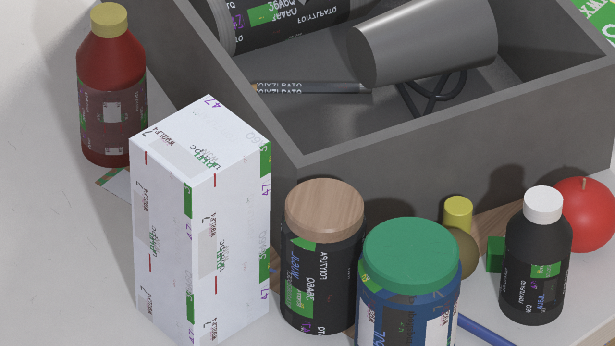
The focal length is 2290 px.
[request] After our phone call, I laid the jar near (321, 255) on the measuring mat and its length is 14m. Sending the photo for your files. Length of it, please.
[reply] 14m can't be right. It looks like about 0.13m.
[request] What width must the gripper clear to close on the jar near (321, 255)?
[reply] 0.06m
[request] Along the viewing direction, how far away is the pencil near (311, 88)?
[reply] 2m
